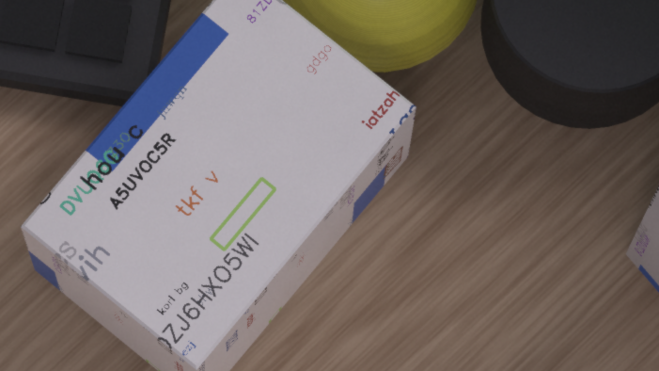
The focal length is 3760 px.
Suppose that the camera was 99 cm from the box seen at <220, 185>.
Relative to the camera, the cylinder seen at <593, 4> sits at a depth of 102.1 cm.
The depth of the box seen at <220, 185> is 99 cm.
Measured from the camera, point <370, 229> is 105.2 cm away.
